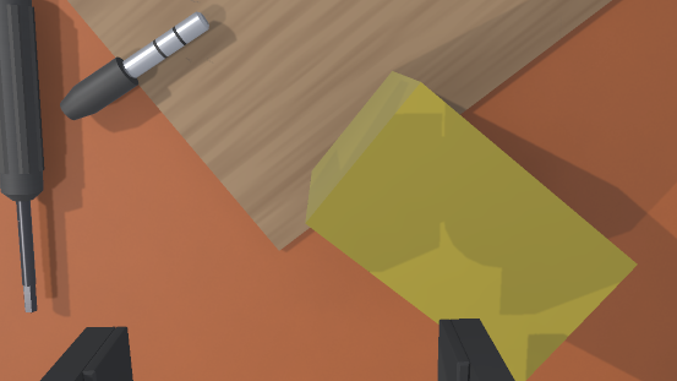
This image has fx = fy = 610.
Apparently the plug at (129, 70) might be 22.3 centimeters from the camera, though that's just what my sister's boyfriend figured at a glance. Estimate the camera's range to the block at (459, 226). 14.7 centimeters
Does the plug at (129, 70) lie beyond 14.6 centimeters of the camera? Yes
